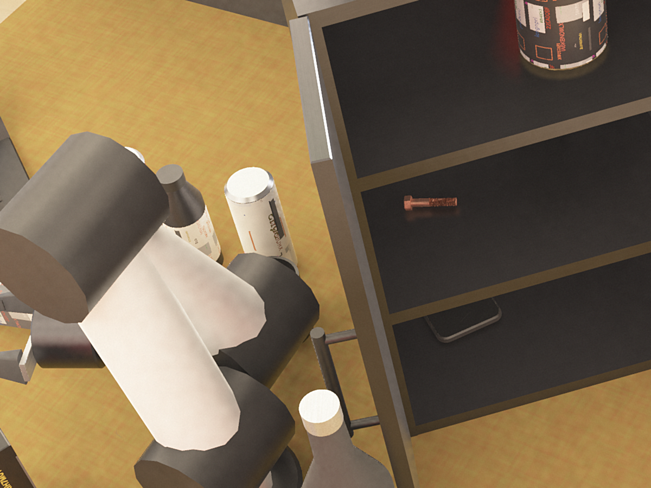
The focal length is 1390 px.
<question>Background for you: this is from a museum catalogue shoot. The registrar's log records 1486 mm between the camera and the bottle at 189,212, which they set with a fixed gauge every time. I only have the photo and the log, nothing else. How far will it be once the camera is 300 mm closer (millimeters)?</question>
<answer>1186</answer>
